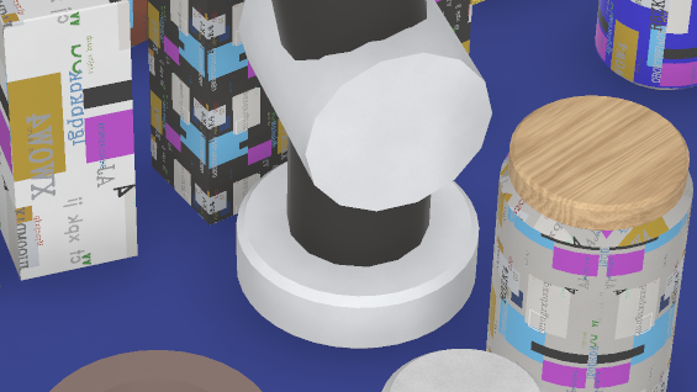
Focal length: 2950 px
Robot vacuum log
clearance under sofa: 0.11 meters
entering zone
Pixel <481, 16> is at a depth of 1.65 meters.
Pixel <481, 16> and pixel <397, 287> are 0.27 meters apart.
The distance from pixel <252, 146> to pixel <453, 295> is 0.13 meters.
